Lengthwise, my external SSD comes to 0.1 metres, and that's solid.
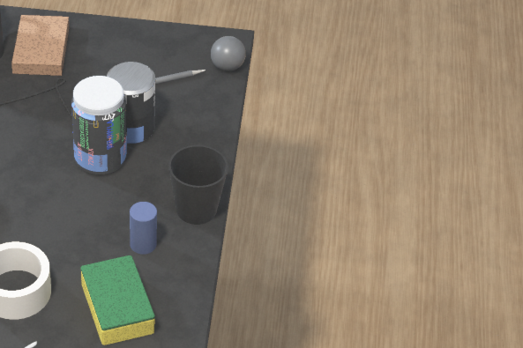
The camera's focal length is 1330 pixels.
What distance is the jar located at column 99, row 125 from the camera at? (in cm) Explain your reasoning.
Real size ≈ 14.9 cm
Opposite edges: (98, 76), (98, 174)
Apparent size = 174 - 76 = 98 px
Distance from the camera = focal length × real size / apparent size = 1330 × 14.9 / 98 = 202.2 cm
